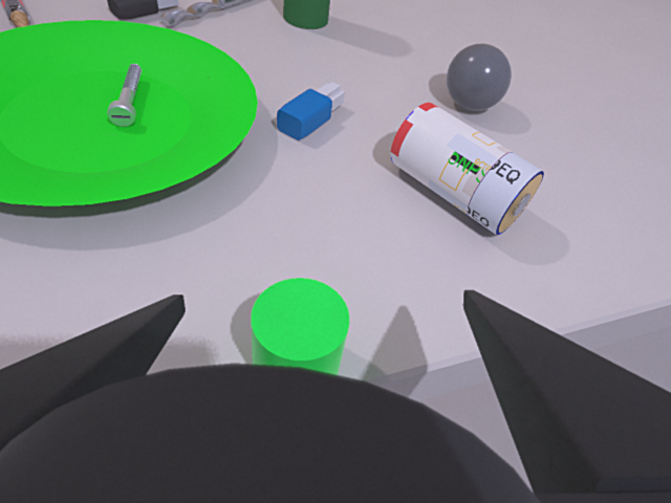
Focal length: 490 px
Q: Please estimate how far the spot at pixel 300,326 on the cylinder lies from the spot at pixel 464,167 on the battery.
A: 4.1 inches
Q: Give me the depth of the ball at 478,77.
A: 10.1 inches
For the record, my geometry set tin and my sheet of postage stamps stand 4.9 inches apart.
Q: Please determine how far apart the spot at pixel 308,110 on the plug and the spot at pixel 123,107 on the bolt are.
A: 3.3 inches
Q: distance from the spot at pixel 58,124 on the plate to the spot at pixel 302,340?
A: 6.5 inches
